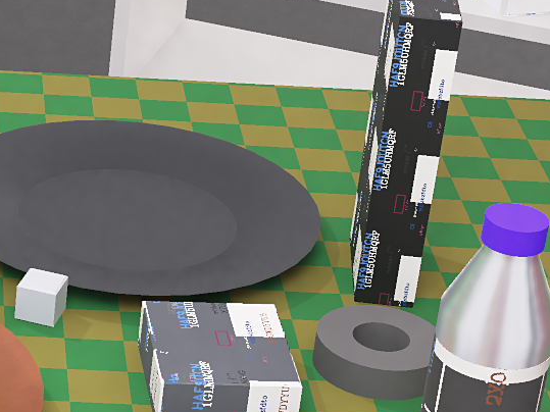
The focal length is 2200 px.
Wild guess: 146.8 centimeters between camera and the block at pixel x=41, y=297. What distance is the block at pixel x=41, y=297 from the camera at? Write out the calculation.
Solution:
Actual span ~ 2.8 cm
Edges: (17, 292), (65, 303)
Span in pixels = sqrt((65 - 17)**2 + (303 - 292)**2) = 49 px
Depth = focal length * actual span / span in pixels = 2200 * 2.8 / 49 = 125.7 cm
